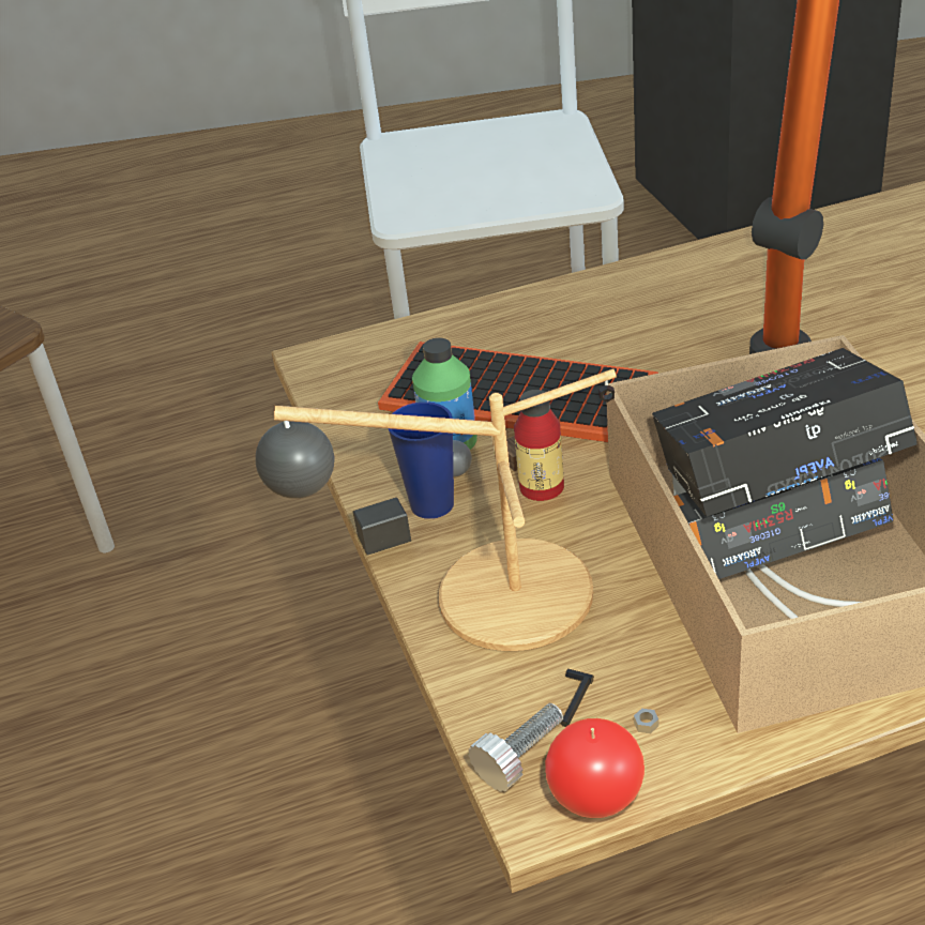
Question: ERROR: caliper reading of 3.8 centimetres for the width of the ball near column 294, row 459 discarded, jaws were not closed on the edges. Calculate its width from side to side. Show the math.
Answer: Depth ≈ 117.7 cm
Edges: (267, 431), (322, 486)
Size in the image = √((322 − 267)² + (486 − 431)²) = 78 px
Focal length ≈ 1370 px
Real size = depth × size in the image ÷ focal length = 117.7 × 78 ÷ 1370 = 6.7 cm
